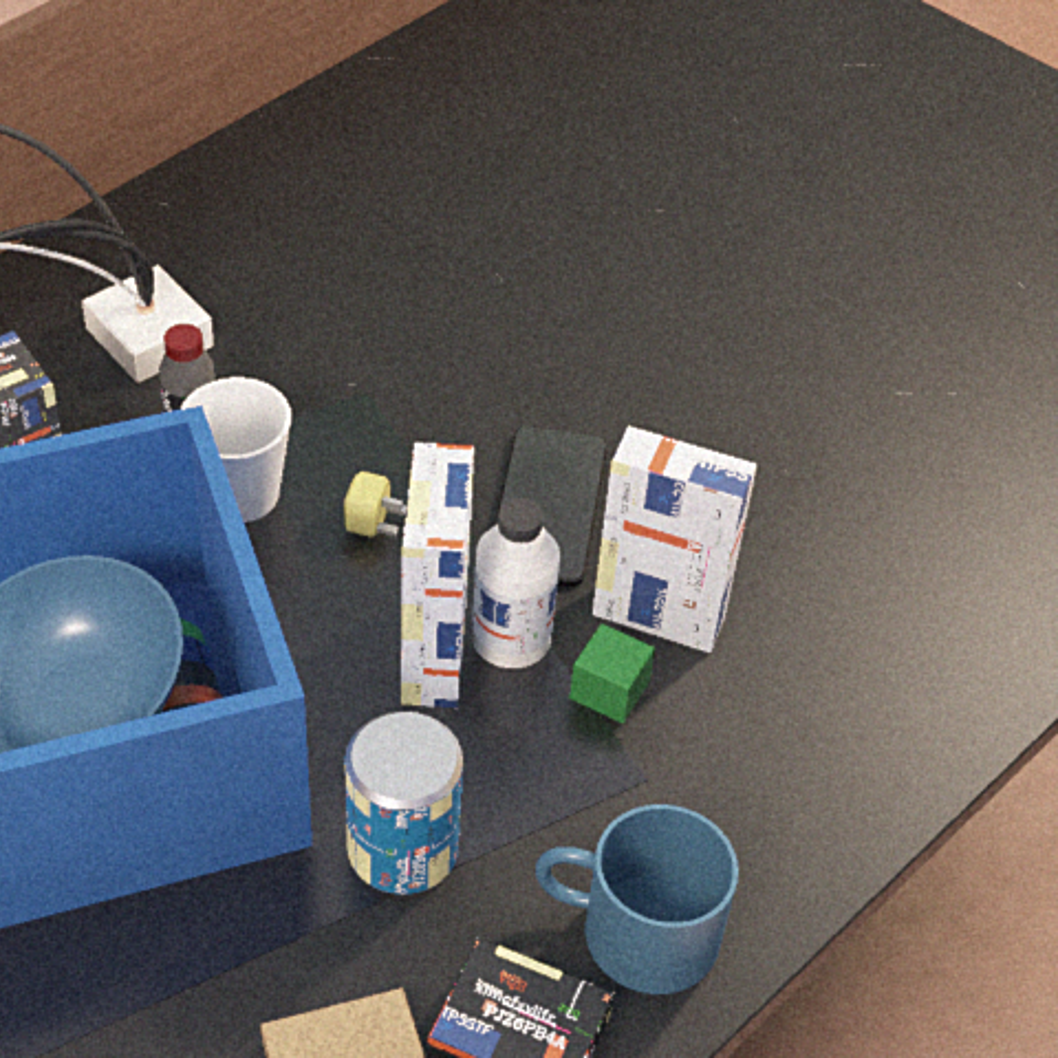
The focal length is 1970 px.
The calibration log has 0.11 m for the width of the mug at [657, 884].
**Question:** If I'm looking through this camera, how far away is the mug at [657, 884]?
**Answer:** 1.27 m.

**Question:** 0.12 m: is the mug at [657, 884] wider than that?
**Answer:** No.

